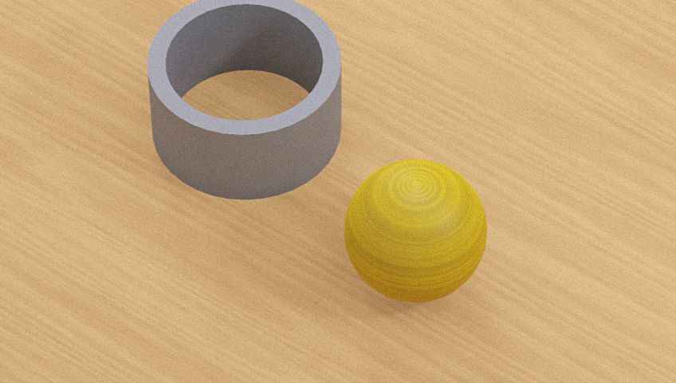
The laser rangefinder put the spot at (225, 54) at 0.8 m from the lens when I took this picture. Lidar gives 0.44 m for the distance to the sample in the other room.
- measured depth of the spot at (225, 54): 0.8 m
